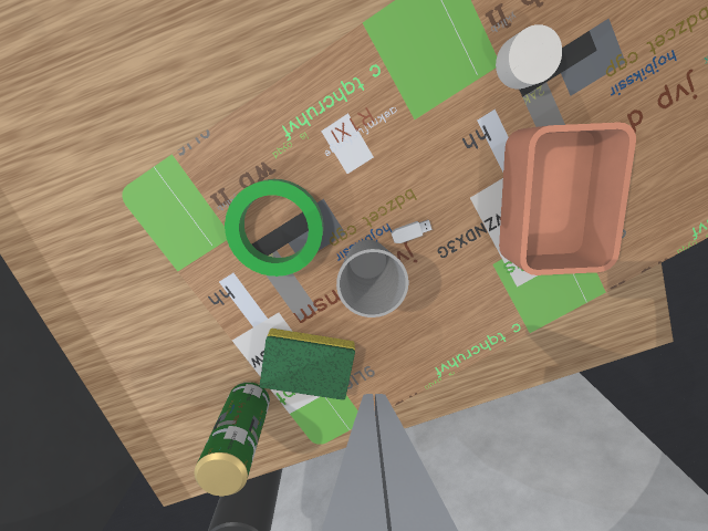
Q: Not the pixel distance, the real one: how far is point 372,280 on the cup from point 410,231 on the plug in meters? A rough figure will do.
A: 0.07
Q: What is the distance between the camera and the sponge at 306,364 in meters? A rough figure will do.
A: 0.48
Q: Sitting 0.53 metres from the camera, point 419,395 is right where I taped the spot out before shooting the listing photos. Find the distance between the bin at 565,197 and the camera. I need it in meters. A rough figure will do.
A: 0.46
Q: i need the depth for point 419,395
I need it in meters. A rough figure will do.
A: 0.53
